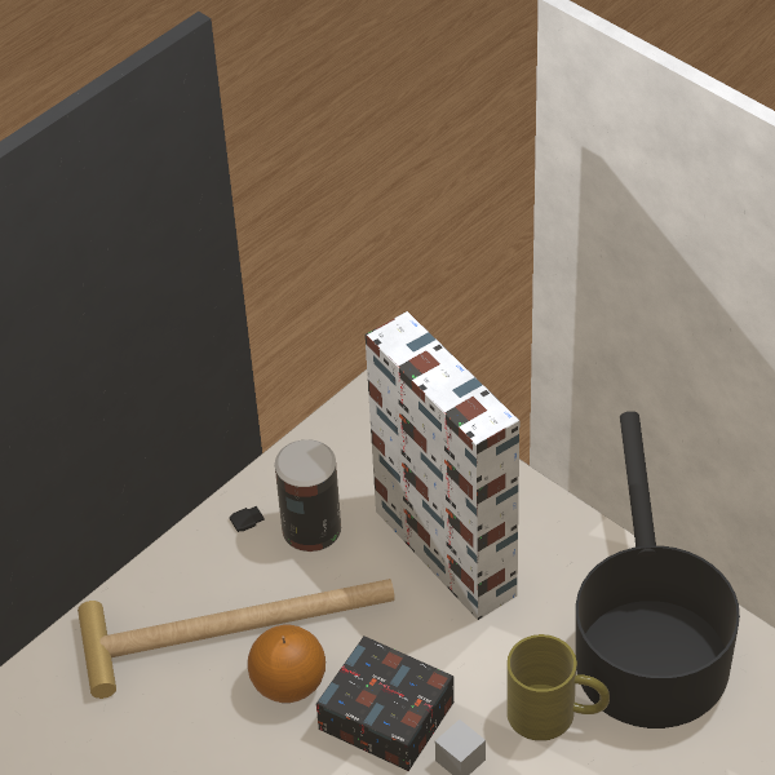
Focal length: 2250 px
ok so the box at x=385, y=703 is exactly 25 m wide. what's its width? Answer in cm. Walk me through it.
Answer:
25 m can't be right, so I'll go by the picture.
Depth: about 231.4 cm
Edges: (333, 678), (436, 726)
Size in pixels = sqrt((436 - 333)^2 + (726 - 678)^2) = 114 px
True size = depth * size in pixels / focal length = 231.4 * 114 / 2250 = 11.7 cm
